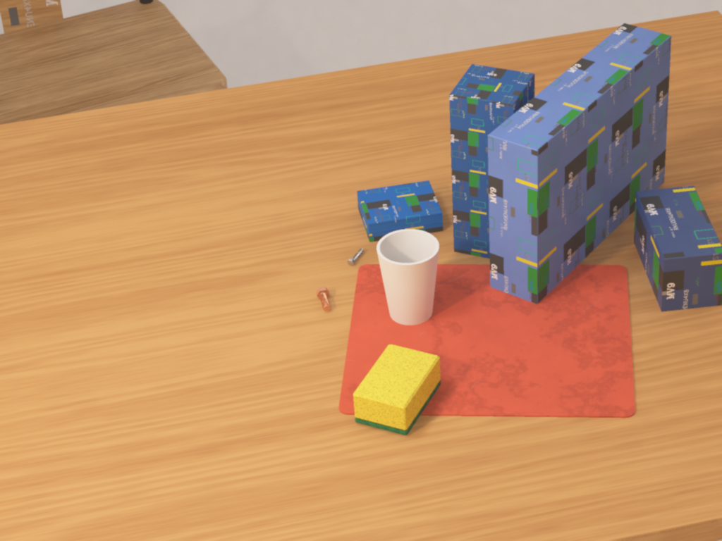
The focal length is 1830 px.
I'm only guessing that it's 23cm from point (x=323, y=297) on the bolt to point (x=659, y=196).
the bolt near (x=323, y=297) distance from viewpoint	198cm
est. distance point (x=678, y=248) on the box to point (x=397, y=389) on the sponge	35cm
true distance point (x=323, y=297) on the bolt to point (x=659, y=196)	38cm
